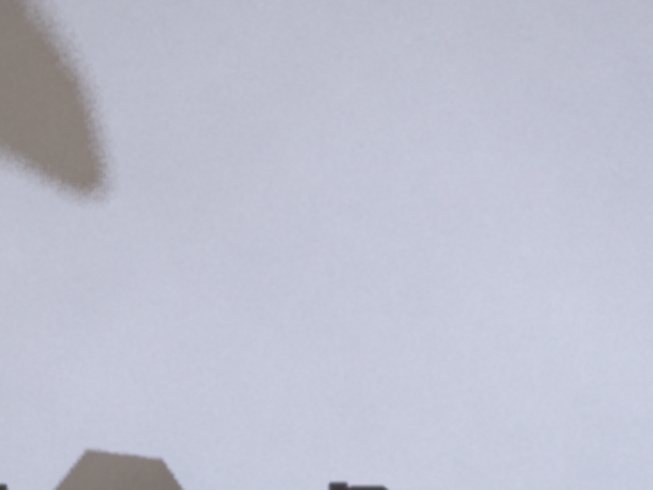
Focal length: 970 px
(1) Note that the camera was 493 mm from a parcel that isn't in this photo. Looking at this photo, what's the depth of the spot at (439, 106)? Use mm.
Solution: 211
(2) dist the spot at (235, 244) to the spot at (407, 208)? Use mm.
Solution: 36
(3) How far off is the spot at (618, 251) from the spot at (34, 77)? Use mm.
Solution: 131
